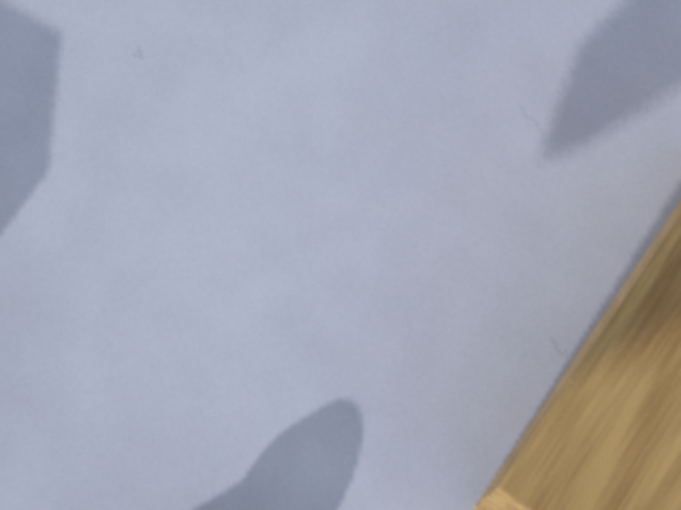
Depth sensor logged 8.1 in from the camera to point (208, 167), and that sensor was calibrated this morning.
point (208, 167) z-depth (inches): 8.1
